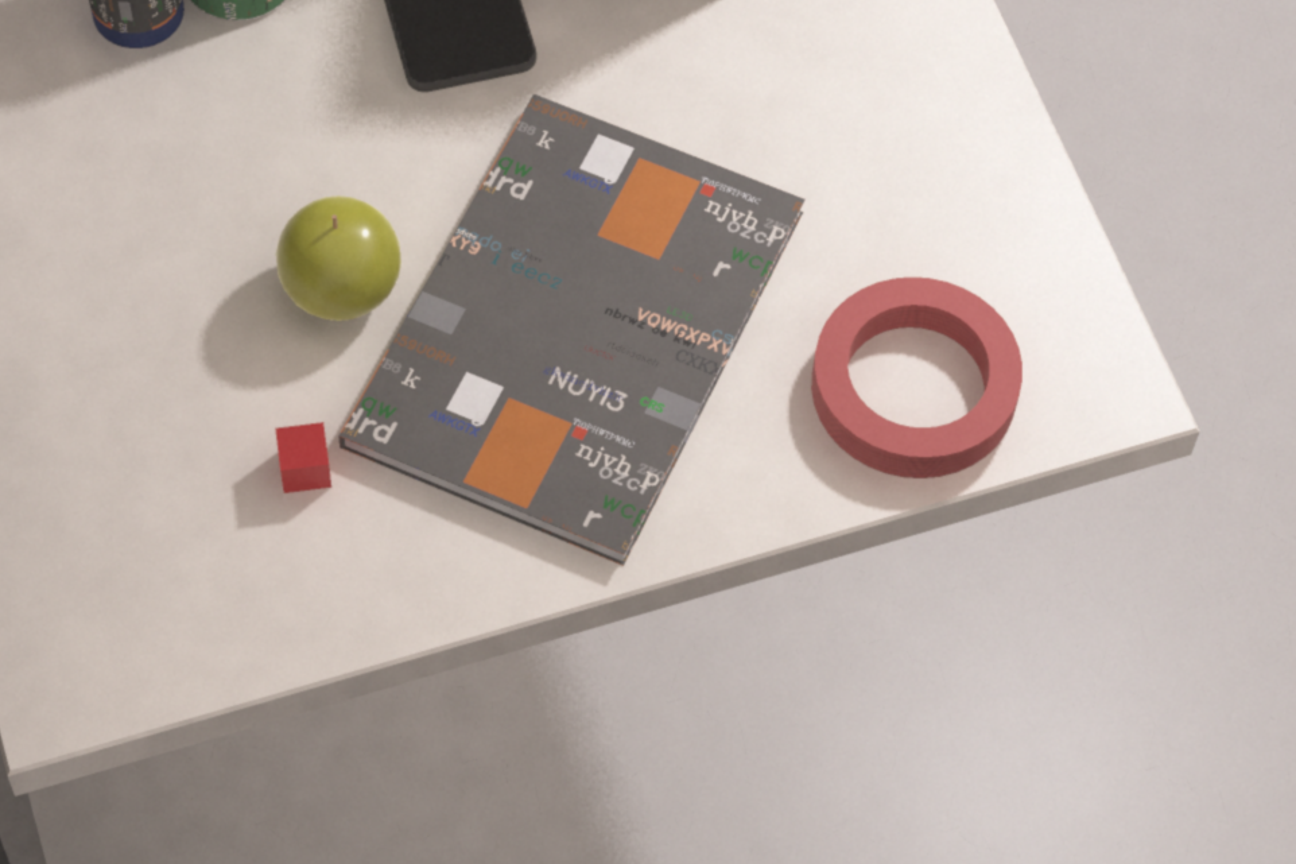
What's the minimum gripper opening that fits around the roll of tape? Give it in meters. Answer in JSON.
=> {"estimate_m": 0.11}
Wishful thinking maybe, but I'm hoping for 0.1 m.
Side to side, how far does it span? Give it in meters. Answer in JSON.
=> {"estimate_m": 0.11}
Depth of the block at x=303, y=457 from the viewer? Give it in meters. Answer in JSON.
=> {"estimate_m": 1.67}
